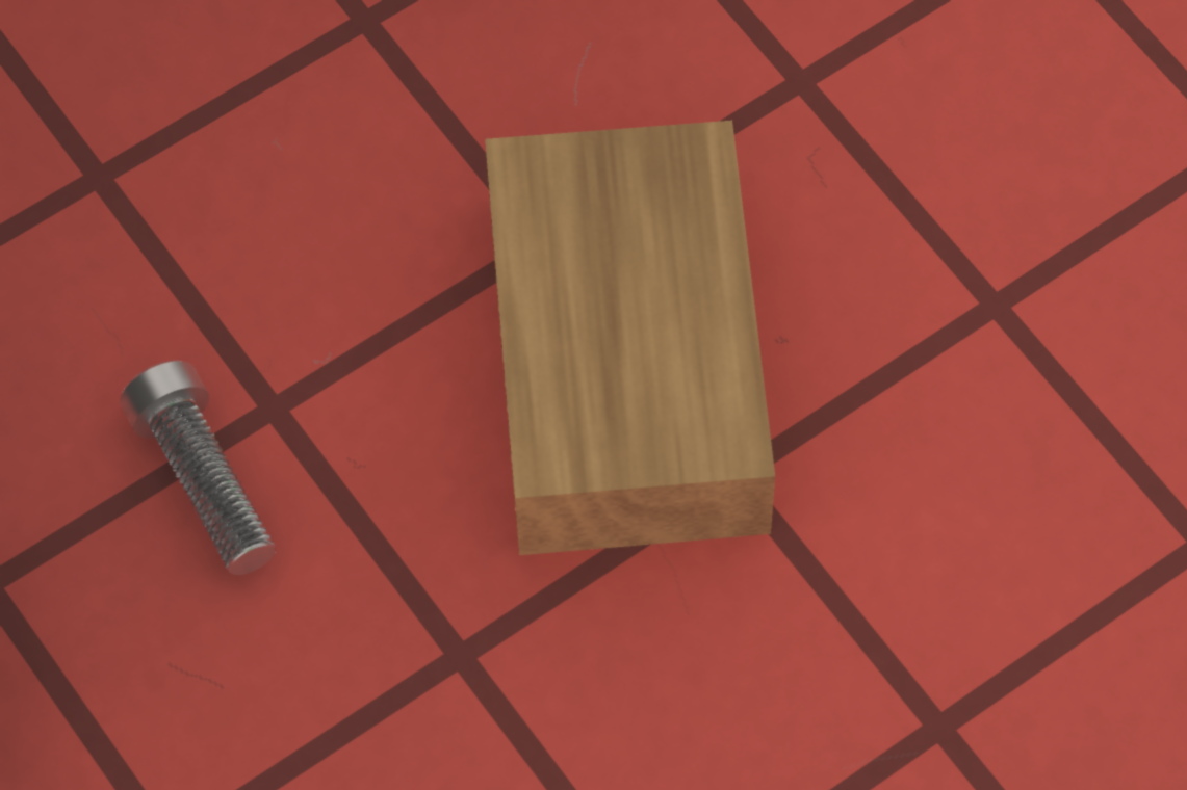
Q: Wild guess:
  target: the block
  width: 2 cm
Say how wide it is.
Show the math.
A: Distance from the camera ≈ 50.8 cm
Edge pixels: (503, 347), (757, 326)
Size in pixels = √((757 - 503)² + (347 - 326)²) = 255 px
Focal length ≈ 3430 px
Actual size = distance from the camera × size in pixels / focal length = 50.8 × 255 / 3430 = 3.8 cm
